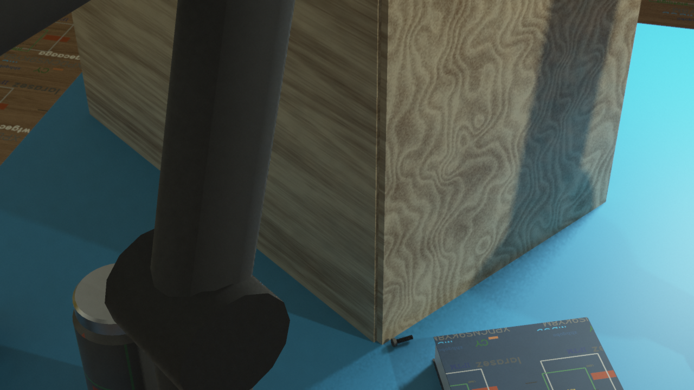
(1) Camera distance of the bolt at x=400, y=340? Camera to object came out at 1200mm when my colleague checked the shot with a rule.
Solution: 1200mm
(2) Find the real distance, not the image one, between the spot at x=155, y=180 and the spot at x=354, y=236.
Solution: About 407mm
